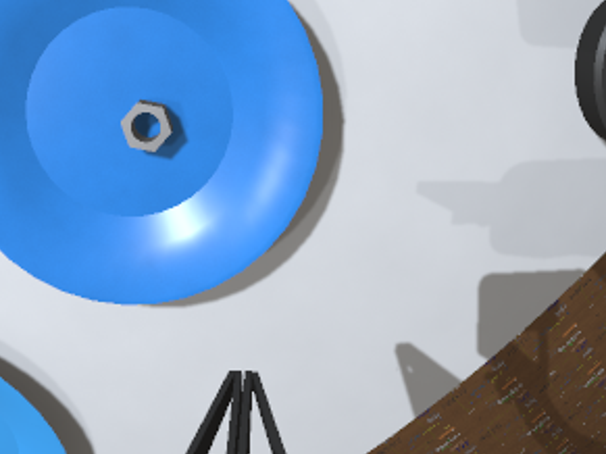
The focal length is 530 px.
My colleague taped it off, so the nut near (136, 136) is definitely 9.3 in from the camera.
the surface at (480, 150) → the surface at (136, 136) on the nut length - 7.1 in
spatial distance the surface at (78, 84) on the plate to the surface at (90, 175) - 1.8 in
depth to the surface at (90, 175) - 9.7 in
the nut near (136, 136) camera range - 9.3 in
